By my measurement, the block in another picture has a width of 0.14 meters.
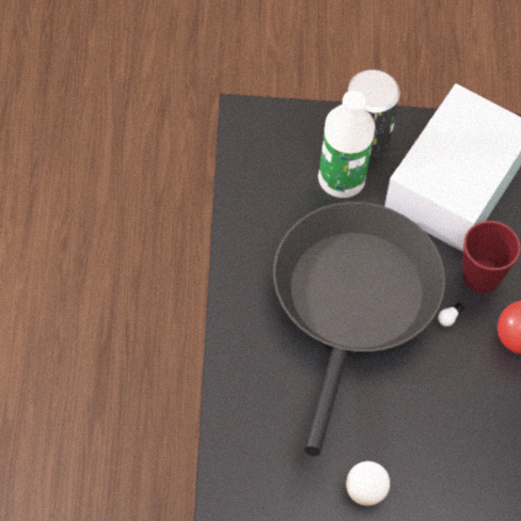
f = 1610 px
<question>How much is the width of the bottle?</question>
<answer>0.07 meters.</answer>
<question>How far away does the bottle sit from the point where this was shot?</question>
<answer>2.24 meters.</answer>
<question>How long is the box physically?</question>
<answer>0.21 meters.</answer>
